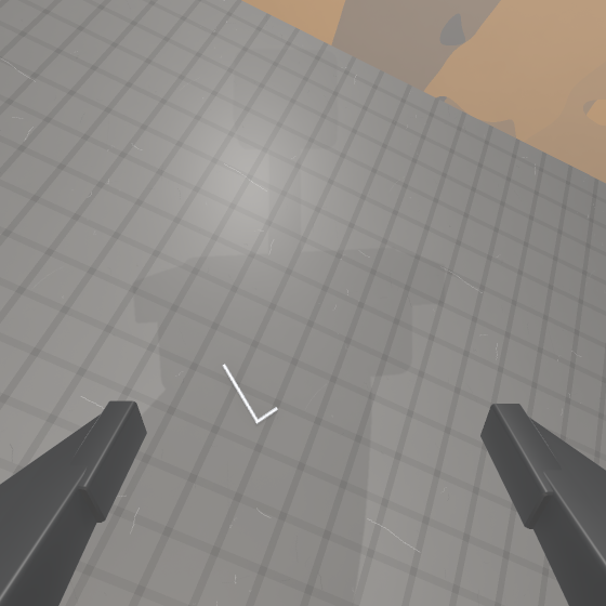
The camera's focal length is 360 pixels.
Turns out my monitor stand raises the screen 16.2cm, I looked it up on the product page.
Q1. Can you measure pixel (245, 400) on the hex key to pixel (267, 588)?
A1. approximately 13.8cm

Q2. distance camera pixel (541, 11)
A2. approximately 41.5cm

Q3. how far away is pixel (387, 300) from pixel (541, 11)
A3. approximately 38.9cm

